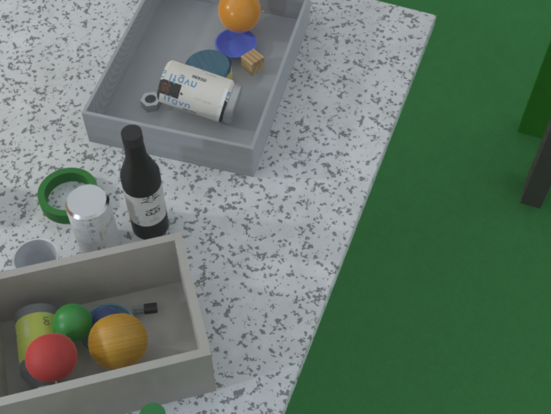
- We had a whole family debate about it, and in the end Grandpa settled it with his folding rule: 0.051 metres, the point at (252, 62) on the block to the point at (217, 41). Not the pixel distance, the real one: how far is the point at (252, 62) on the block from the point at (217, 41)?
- 0.051 metres
